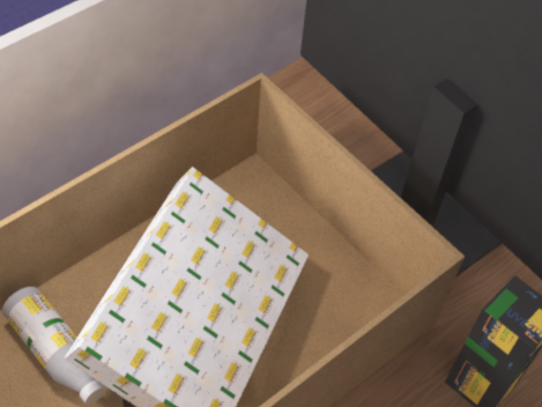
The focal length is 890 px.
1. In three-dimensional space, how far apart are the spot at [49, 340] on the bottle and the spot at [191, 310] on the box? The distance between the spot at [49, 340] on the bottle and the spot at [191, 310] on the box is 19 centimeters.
19 centimeters
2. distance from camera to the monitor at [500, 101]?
107.2 centimeters
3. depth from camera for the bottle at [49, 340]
112.2 centimeters
